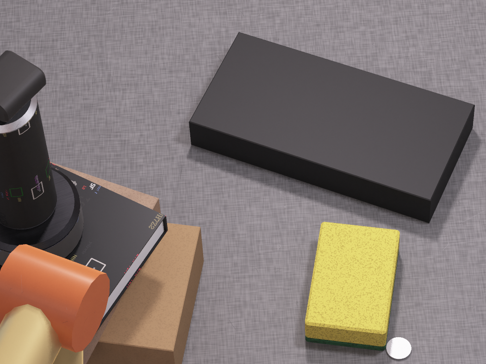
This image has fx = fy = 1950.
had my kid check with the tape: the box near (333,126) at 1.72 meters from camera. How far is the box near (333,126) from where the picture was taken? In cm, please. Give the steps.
Distance from the camera = 172.0 cm (from the question)
There's nothing to calculate: the depth is 172.0 cm.
